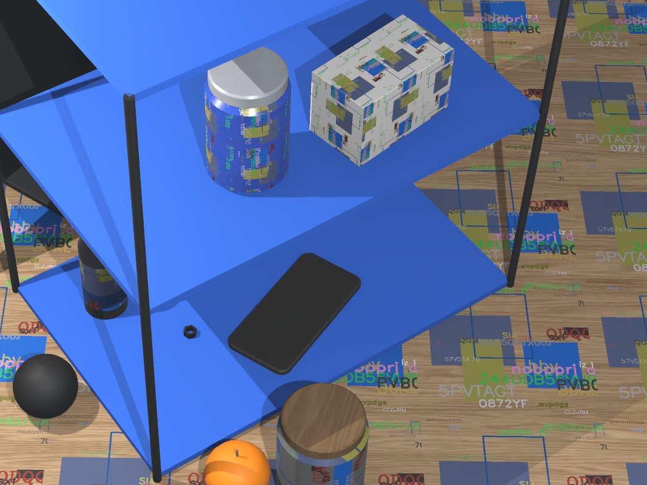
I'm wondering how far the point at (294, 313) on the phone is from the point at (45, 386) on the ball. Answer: 0.9 feet
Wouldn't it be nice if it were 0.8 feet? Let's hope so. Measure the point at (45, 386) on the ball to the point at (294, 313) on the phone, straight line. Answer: 0.9 feet
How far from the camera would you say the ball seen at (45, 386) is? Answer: 5.2 feet
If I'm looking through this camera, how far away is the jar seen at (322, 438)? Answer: 4.9 feet
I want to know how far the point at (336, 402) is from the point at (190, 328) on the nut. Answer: 0.8 feet
